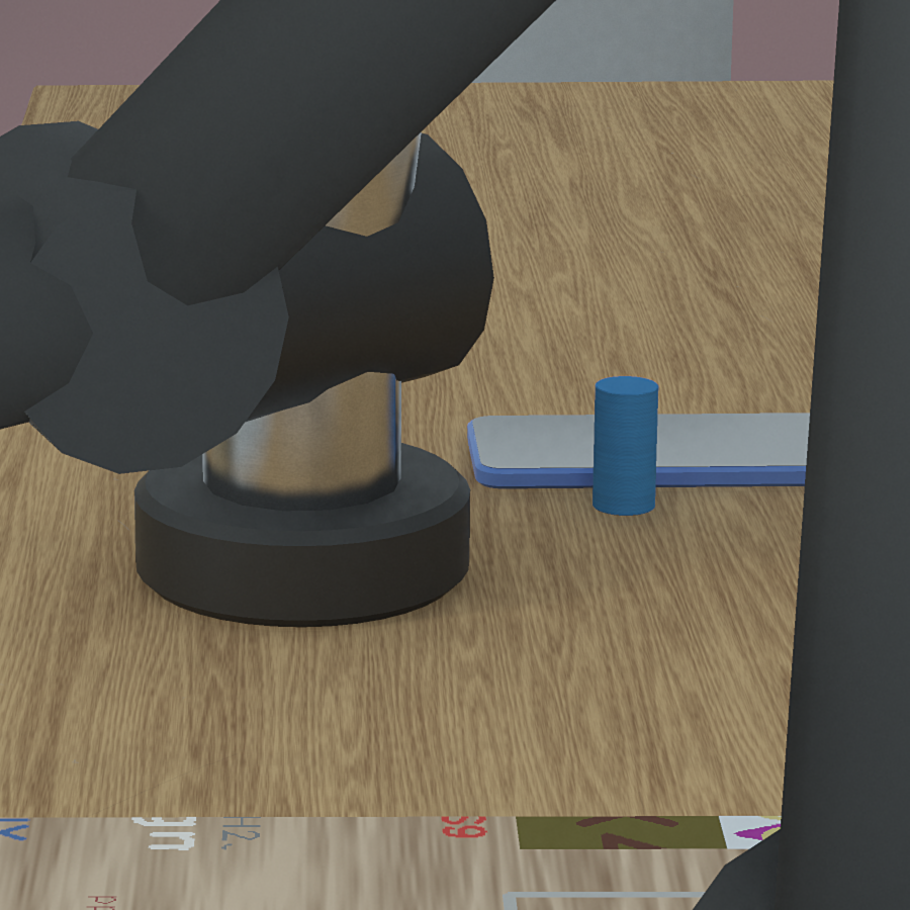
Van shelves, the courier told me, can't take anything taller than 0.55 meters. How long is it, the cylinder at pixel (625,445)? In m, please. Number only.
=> 0.05
